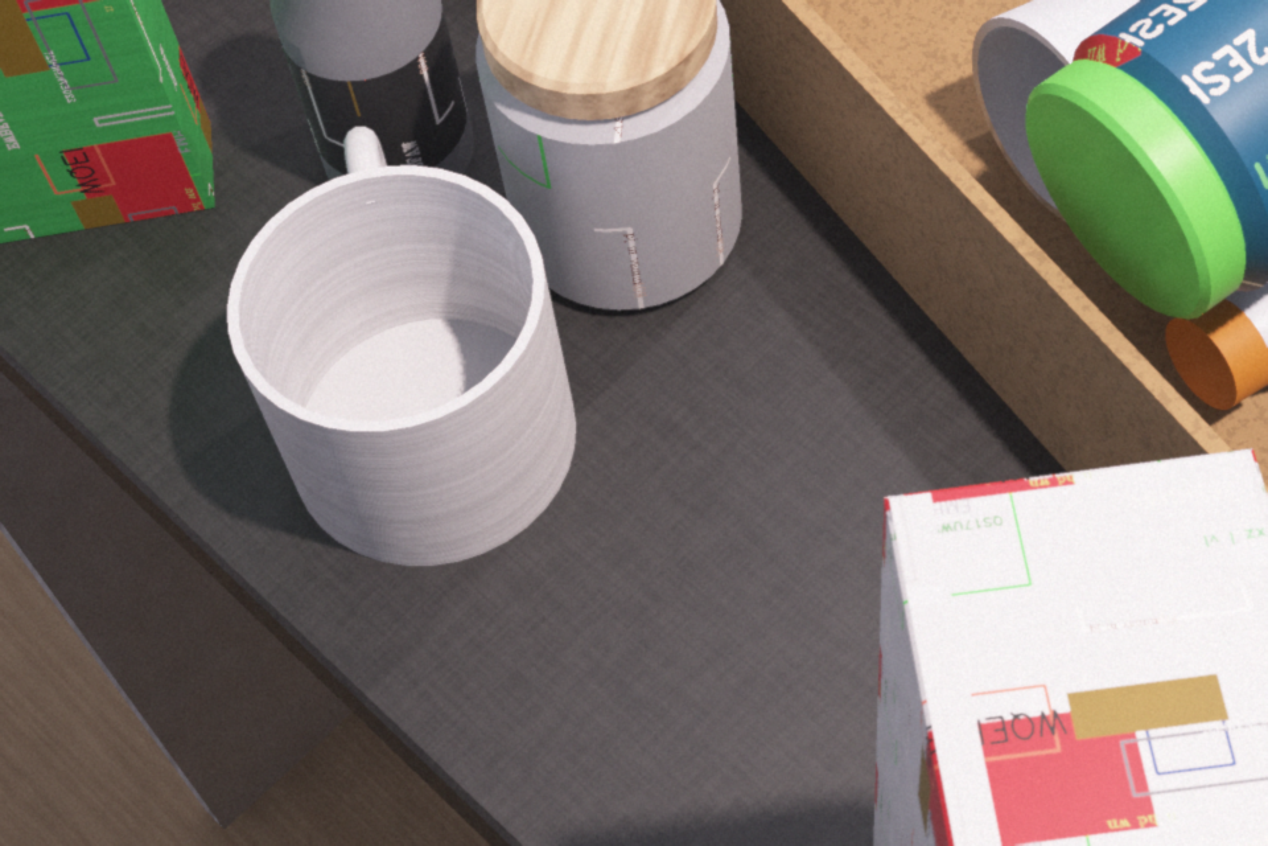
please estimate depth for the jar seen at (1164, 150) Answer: 0.523 m
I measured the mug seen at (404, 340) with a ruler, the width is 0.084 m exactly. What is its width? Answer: 0.084 m
